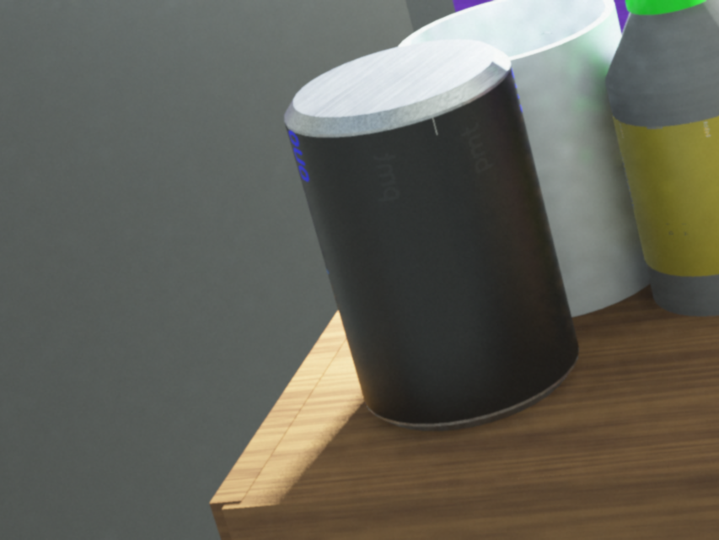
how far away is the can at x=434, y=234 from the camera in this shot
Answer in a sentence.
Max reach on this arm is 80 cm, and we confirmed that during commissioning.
The can at x=434, y=234 has a depth from the camera of 63.5 cm.
